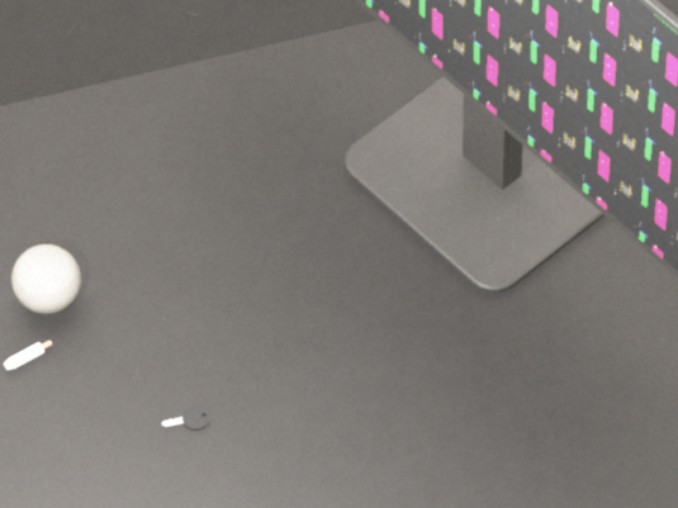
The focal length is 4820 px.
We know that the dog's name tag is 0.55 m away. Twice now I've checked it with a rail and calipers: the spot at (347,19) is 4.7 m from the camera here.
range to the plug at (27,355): 3.62 m.
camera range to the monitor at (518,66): 3.53 m.
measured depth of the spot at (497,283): 3.65 m.
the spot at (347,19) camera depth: 4.7 m.
